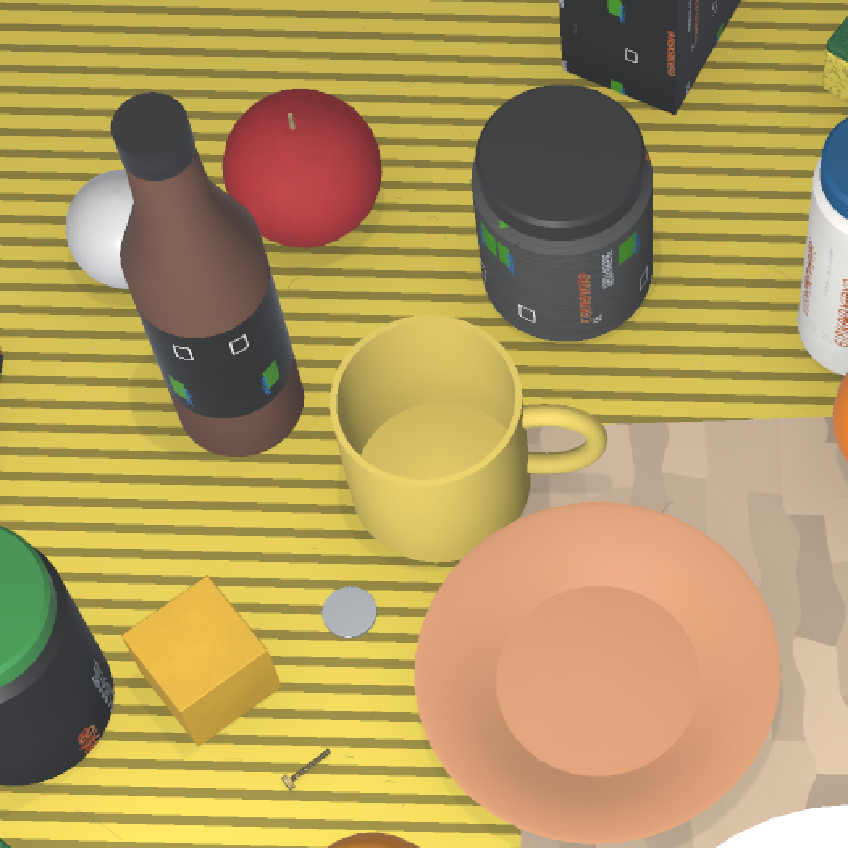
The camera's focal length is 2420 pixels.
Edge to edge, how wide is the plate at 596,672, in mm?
161mm
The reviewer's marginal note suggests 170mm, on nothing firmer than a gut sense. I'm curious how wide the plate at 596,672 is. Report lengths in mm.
161mm
